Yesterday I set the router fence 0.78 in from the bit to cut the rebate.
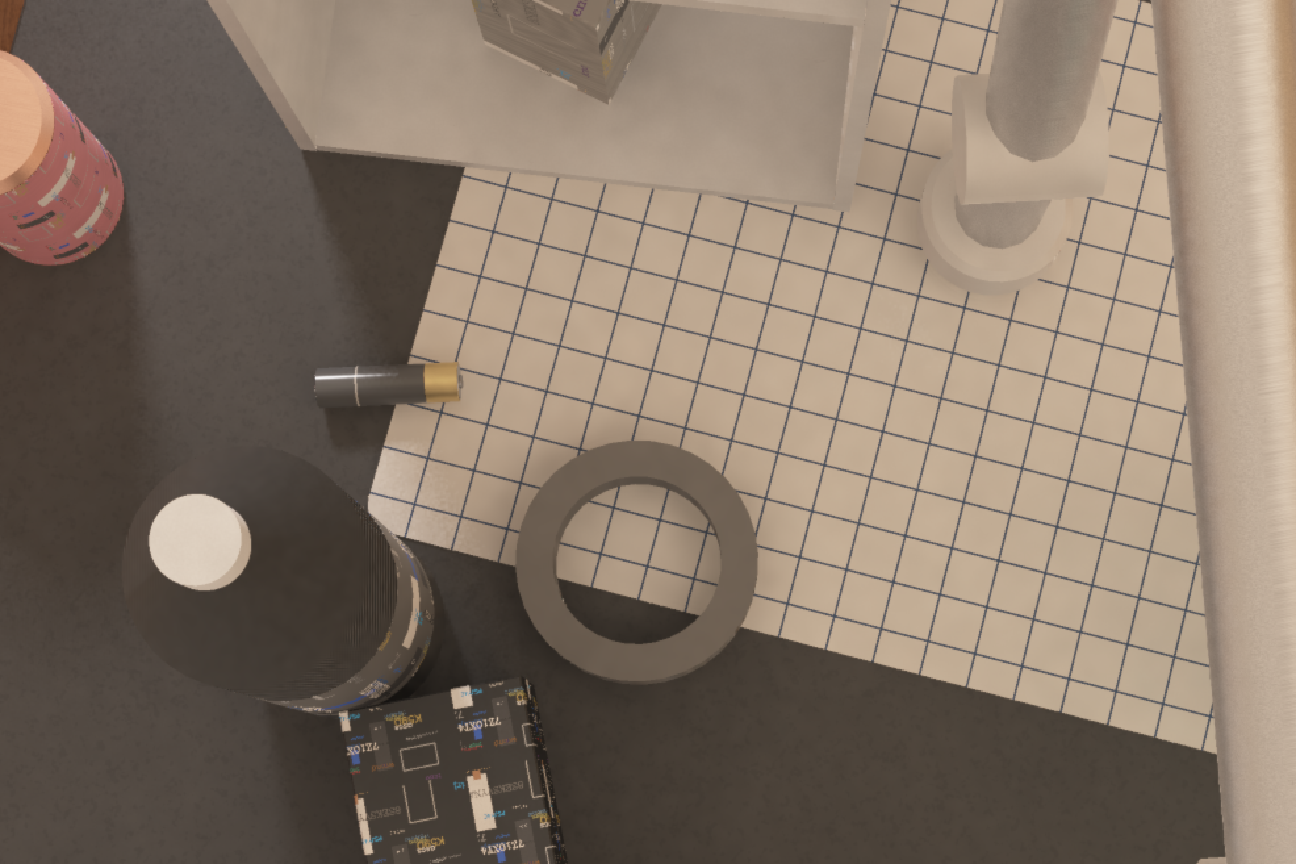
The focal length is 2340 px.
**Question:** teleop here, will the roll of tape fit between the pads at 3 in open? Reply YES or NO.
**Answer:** NO.

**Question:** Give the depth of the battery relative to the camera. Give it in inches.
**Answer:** 42

